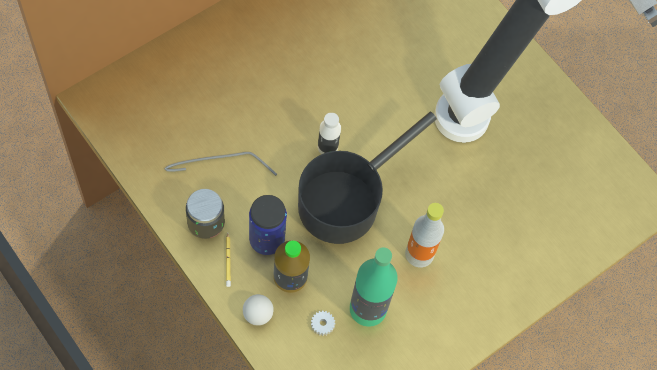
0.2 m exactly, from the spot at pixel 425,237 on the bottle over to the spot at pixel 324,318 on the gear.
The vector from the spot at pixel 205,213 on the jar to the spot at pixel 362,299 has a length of 0.3 m.
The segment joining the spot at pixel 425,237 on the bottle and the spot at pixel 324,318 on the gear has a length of 0.2 m.
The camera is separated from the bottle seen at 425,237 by 1.7 m.
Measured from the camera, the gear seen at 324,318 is 1.8 m away.
